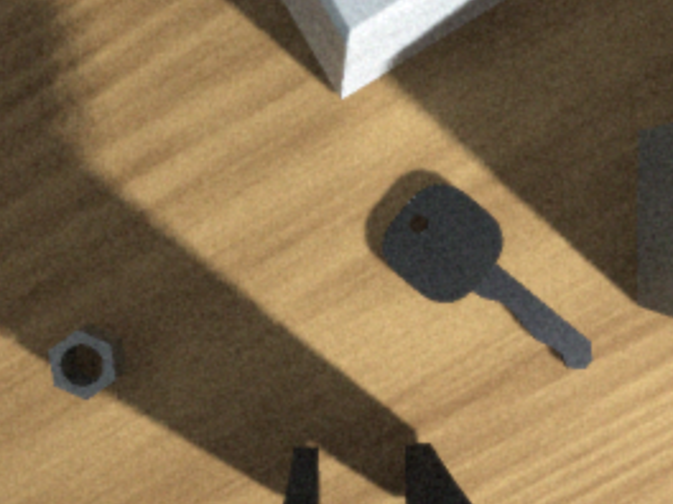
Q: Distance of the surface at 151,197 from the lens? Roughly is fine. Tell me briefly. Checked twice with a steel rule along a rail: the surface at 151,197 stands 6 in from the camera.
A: Depth: 6 in.
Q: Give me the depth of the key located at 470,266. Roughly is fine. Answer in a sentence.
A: It's 6 in away.
